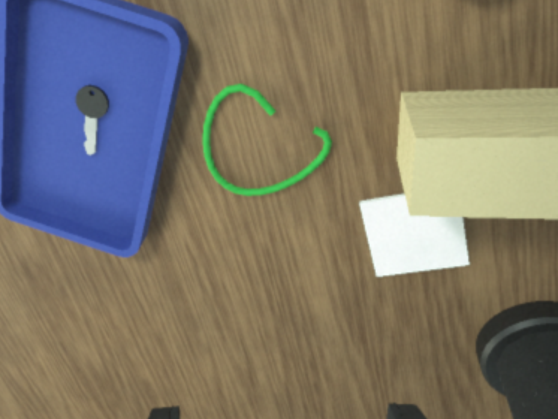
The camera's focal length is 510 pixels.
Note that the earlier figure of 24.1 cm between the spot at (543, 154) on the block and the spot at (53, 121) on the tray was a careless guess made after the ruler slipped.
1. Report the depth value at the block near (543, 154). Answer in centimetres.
25.6 cm
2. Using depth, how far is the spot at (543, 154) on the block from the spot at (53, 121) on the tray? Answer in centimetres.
31 cm
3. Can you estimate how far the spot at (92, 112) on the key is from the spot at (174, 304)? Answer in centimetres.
18.1 cm
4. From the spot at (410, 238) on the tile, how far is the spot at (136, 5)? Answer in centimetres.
24.5 cm
